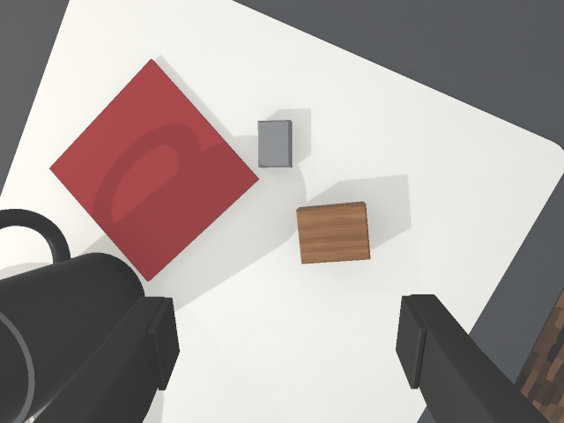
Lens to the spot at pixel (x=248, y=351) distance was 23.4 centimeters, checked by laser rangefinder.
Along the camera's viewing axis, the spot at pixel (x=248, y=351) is 23.4 centimeters out.
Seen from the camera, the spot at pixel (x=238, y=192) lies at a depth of 22.2 centimeters.
